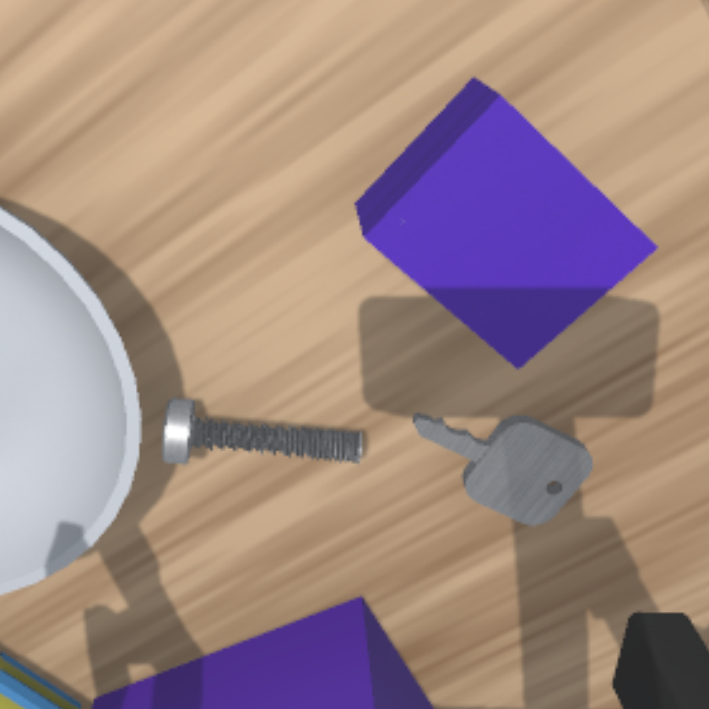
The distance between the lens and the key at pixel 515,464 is 7.9 inches.
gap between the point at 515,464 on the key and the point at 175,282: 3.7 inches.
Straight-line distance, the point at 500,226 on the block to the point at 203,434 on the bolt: 3.3 inches.
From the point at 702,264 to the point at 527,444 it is 2.2 inches.
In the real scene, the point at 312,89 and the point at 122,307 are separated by 2.6 inches, point to point.
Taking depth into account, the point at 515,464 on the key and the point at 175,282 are 3.7 inches apart.
